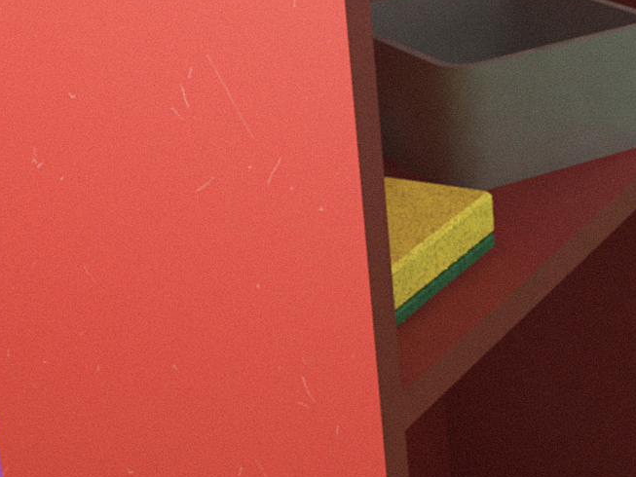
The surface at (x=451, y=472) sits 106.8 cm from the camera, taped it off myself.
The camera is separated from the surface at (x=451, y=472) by 106.8 cm.
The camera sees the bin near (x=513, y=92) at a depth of 74.2 cm.
